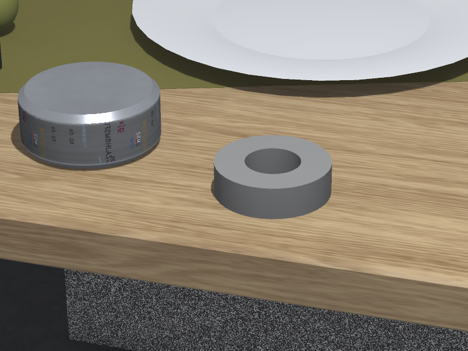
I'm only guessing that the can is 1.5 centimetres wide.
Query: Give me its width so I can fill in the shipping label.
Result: Approx. 8.4 centimetres
